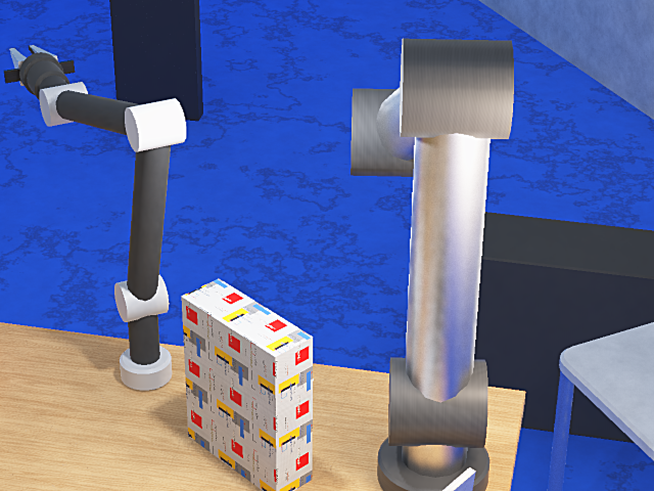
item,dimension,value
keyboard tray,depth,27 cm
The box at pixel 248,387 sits 185 cm from the camera.
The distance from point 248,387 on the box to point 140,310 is 24 cm.
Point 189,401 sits 197 cm from the camera.
